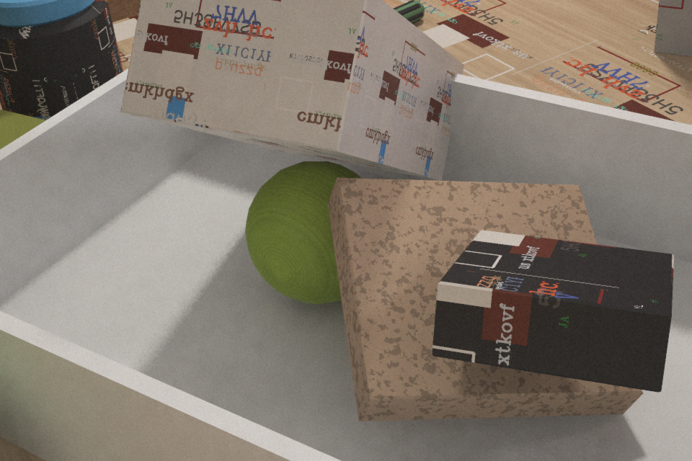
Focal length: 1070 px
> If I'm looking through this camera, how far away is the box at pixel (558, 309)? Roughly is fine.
It's 35 cm away.
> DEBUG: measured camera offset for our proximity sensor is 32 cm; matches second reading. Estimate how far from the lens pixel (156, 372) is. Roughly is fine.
It's 49 cm away.
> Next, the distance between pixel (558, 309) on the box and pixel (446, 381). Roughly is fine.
My estimate is 8 cm.
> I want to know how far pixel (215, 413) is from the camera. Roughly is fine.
I'd say 37 cm.
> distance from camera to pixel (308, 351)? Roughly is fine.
50 cm.
